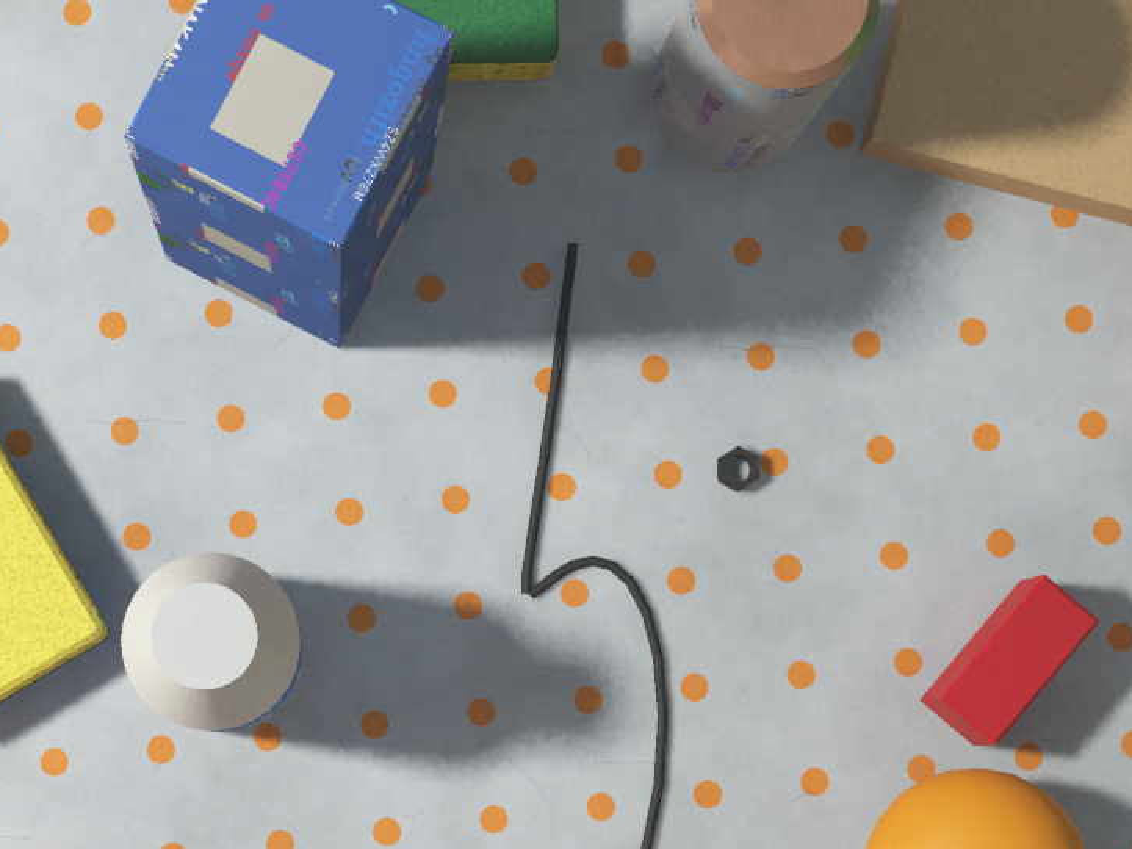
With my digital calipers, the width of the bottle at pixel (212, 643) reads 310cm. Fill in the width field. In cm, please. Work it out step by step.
310cm can't be right, so I'll go by the picture.
Distance ≈ 86.6 cm
Endpoints: (126, 664), (296, 621)
Span in the image = sqrt((296 - 126)^2 + (664 - 621)^2) = 175 px
Focal length ≈ 2970 px
Actual span = distance * span in the image / focal length = 86.6 * 175 / 2970 = 5.1 cm
